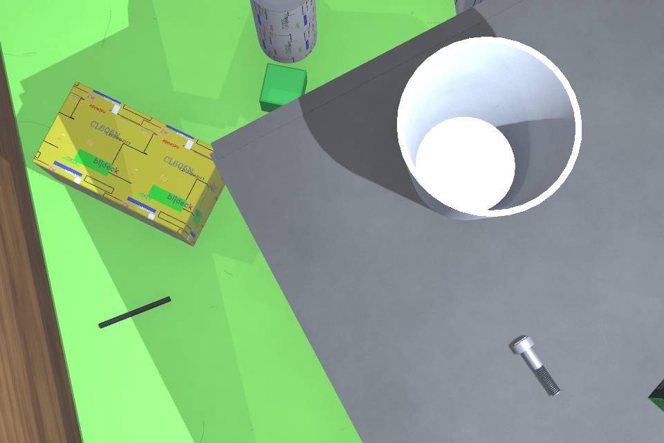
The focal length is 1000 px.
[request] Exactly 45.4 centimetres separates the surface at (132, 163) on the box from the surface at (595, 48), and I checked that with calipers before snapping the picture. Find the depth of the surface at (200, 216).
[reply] 99.2 centimetres
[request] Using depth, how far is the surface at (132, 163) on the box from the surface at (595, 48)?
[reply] 45.4 centimetres
